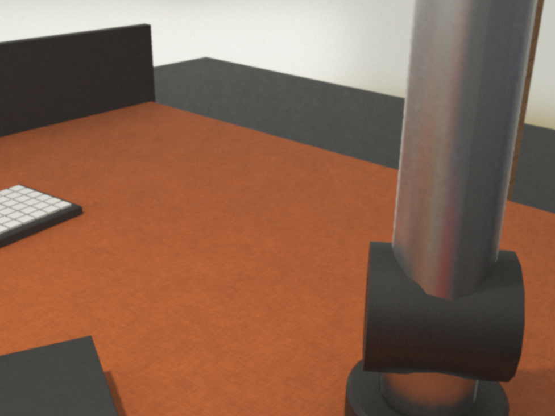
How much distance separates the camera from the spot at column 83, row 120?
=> 133.1 centimeters.
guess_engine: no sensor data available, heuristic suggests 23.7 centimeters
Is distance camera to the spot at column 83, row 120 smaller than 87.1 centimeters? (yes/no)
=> No.
